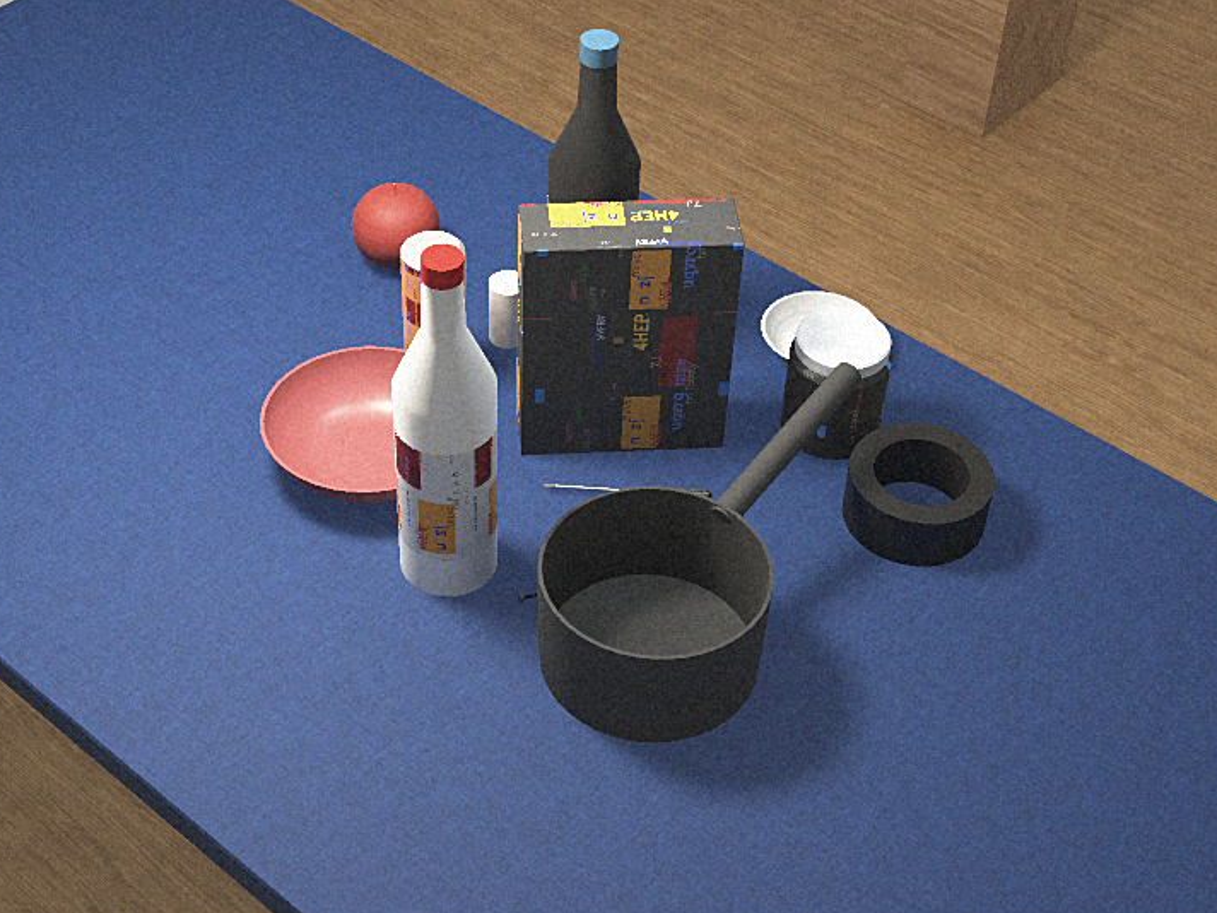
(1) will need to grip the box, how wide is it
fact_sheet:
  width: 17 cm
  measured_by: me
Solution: 17 cm.
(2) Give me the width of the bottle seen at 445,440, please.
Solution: Approx. 7 cm.
